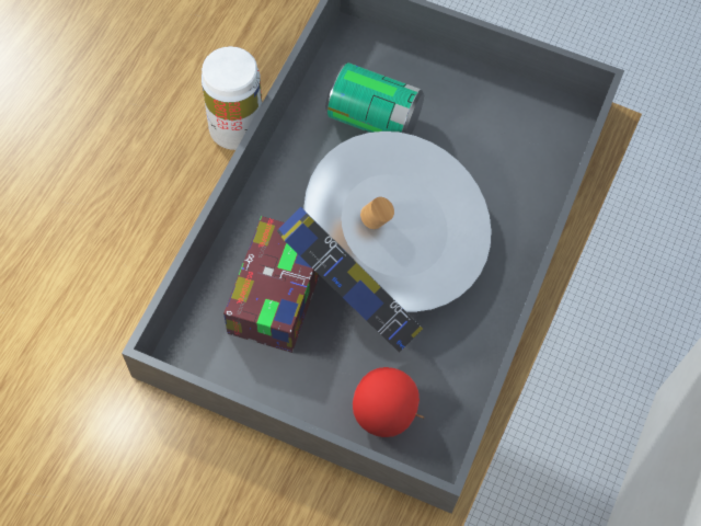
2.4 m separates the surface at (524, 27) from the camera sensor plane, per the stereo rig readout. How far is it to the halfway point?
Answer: 1.2 m
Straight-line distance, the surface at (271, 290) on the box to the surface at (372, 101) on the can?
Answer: 0.27 m
